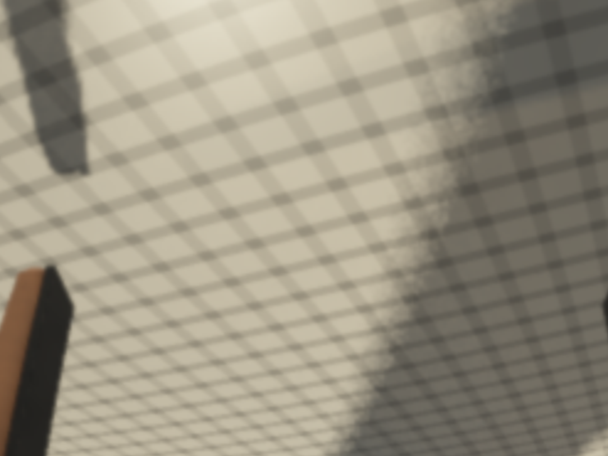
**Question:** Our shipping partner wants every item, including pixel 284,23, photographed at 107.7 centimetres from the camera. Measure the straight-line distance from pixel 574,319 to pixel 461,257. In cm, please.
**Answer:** 4.5 centimetres

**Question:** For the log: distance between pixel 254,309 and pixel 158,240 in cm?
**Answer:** 3.4 centimetres

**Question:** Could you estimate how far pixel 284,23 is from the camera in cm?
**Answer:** 11.9 centimetres

